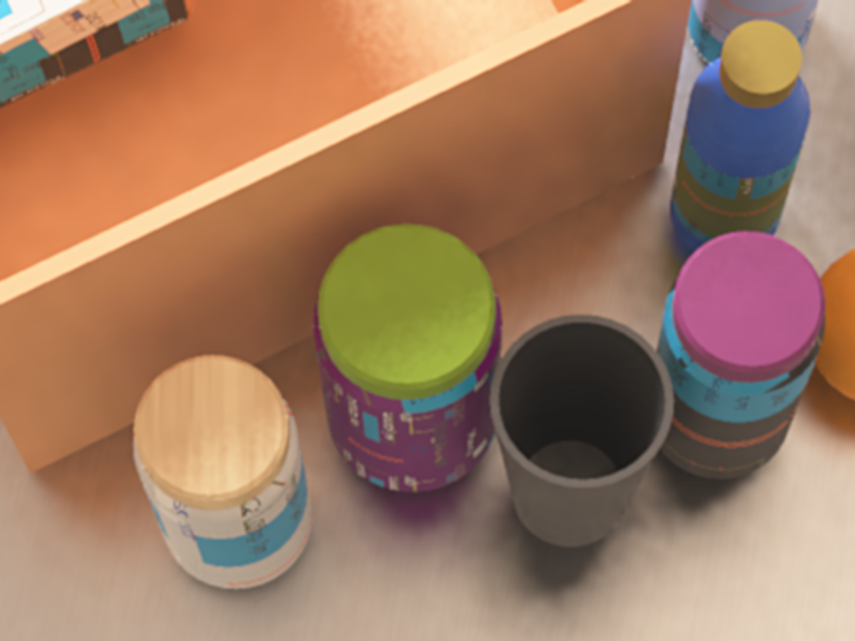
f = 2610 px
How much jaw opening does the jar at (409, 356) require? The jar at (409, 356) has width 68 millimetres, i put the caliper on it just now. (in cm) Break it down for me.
True span = 6.8 cm (given)
There's nothing to calculate: the width is 6.8 cm.
